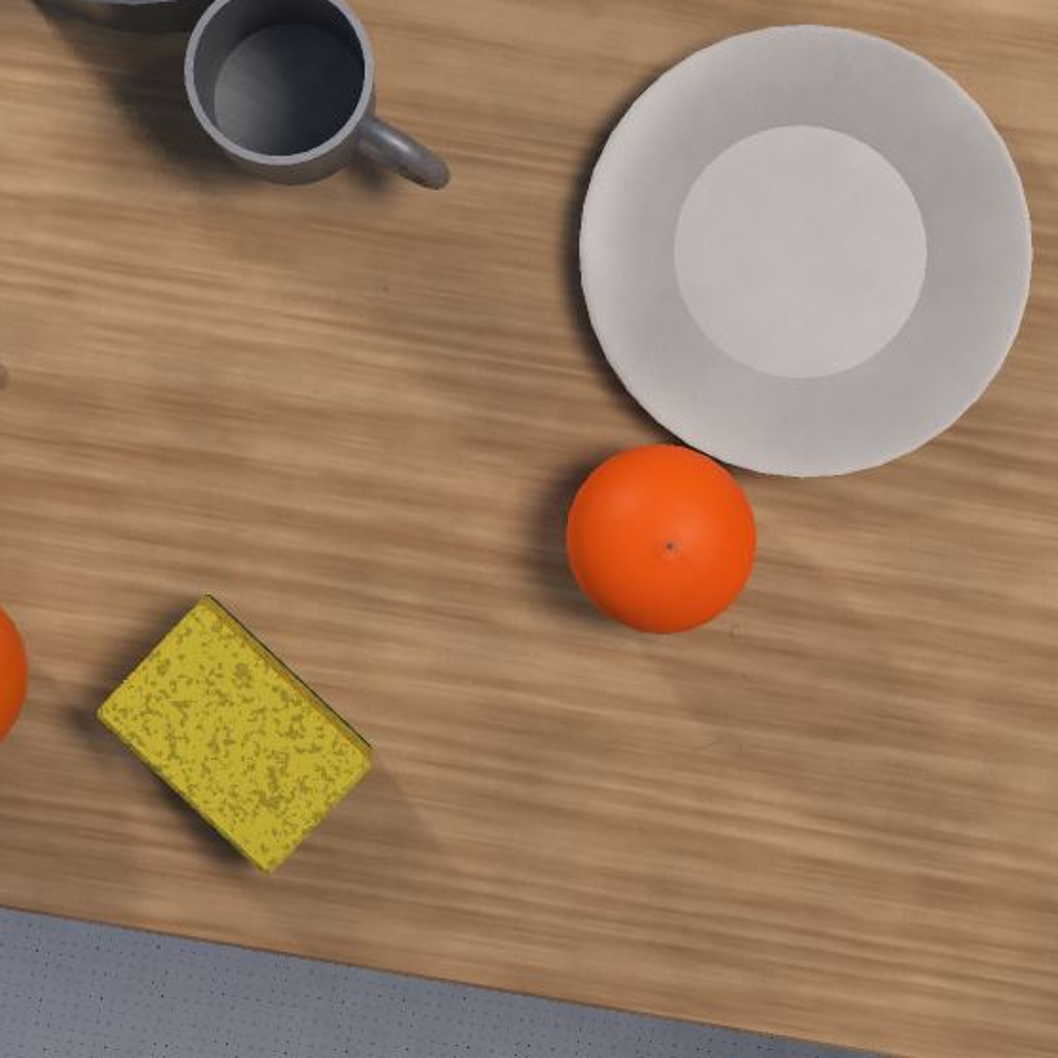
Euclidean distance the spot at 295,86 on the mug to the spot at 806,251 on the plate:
20.7 cm
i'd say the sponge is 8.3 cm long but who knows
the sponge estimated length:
8.8 cm
